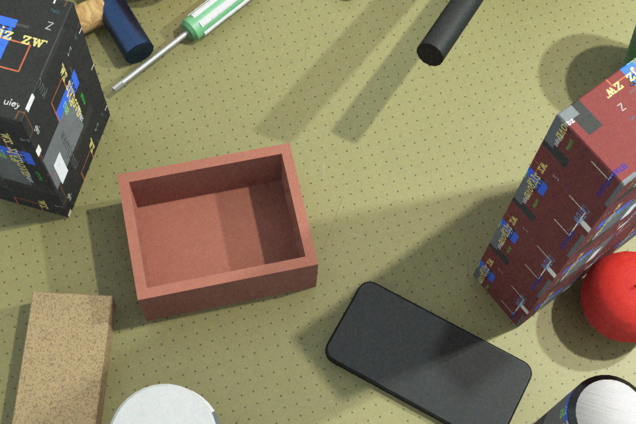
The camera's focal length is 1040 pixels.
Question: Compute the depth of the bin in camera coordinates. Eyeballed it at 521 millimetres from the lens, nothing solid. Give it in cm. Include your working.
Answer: Real span ≈ 13.4 cm
Opposite edges: (129, 248), (305, 213)
Span in pixels = √((305 − 129)² + (248 − 213)²) = 179 px
Depth = focal length × real span / span in pixels = 1040 × 13.4 / 179 = 77.9 cm
